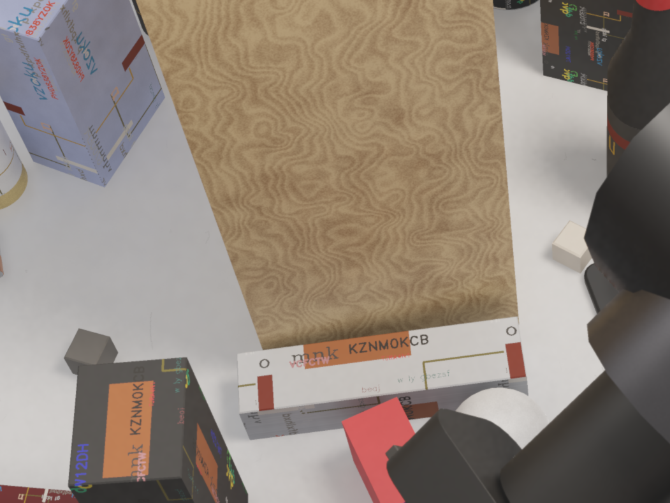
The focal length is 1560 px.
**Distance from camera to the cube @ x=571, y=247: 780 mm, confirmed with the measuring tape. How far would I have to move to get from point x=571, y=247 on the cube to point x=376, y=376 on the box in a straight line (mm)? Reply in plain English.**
Between point x=571, y=247 on the cube and point x=376, y=376 on the box, the distance is 122 millimeters.

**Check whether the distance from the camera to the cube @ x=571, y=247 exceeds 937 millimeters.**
No

